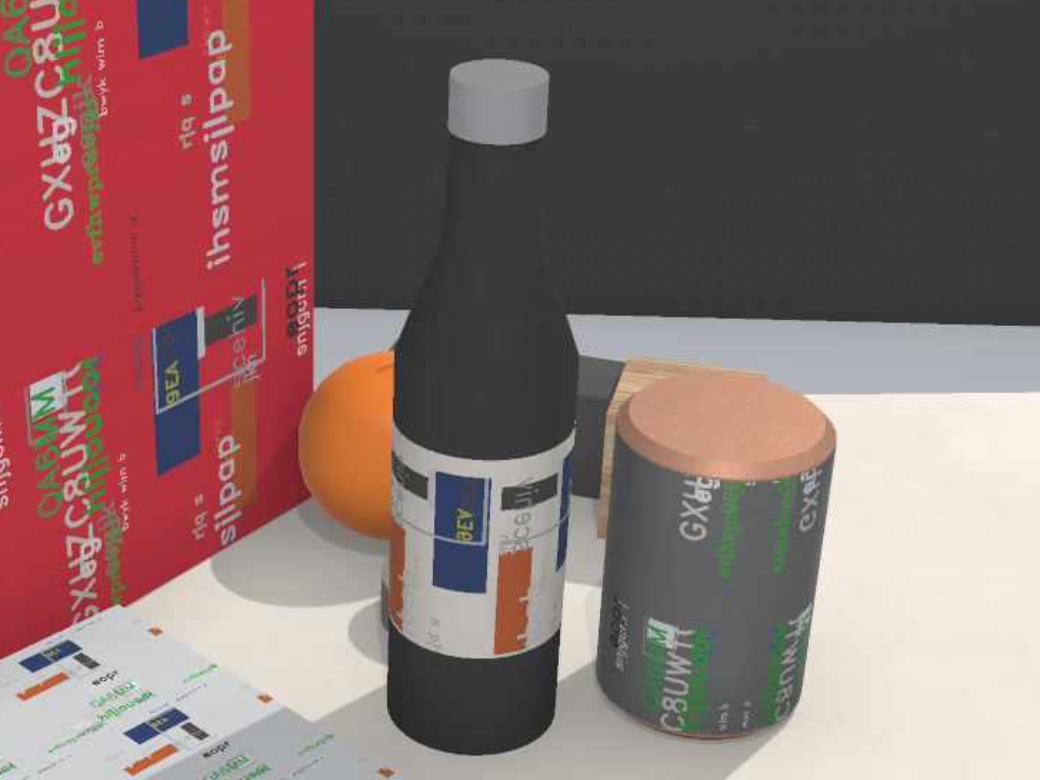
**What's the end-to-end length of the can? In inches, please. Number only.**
5

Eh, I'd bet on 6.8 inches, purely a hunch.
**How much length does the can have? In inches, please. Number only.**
5

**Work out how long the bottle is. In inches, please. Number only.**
9.3

